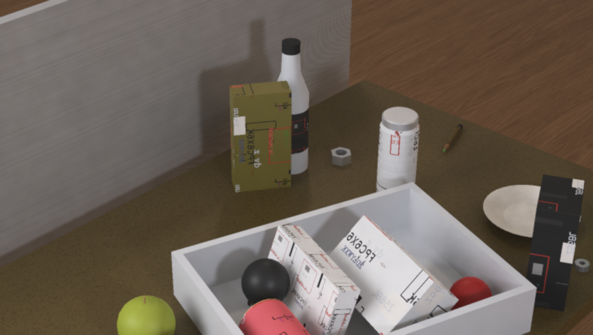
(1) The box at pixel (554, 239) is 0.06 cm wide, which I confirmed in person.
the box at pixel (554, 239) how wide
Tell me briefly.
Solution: 0.06 cm can't be right. It looks like about 0.06 m.
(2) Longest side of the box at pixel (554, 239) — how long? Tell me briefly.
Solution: It comes to about 0.18 m.
